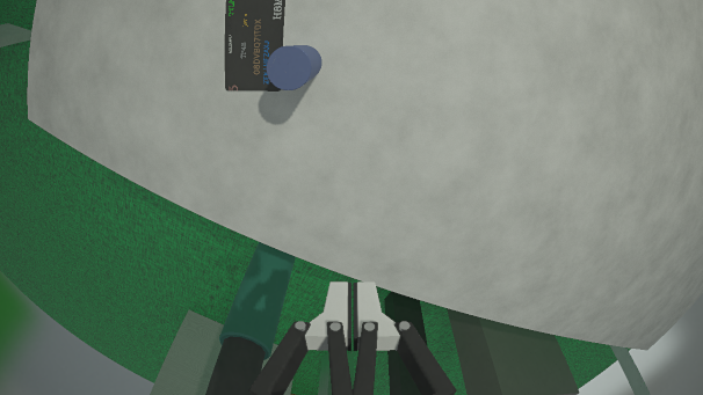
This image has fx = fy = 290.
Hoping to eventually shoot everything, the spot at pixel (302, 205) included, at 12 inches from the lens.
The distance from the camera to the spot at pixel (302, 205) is 11.7 inches.
